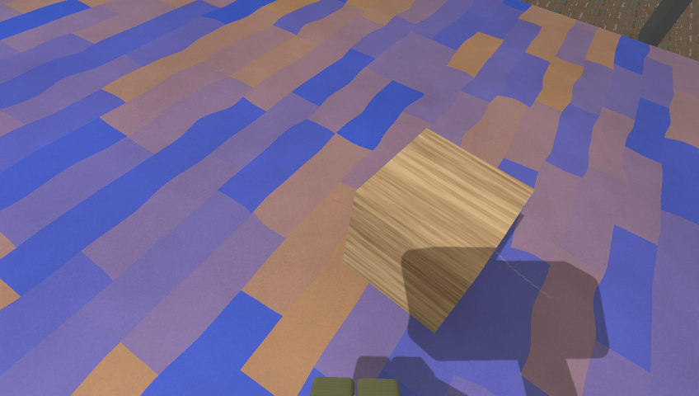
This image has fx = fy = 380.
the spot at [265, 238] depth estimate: 6.2 inches
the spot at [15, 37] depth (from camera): 9 inches
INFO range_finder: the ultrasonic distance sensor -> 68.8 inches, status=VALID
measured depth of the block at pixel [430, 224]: 4.6 inches
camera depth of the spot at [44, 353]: 4.8 inches
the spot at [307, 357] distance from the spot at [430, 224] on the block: 2.4 inches
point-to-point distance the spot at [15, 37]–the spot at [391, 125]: 9 inches
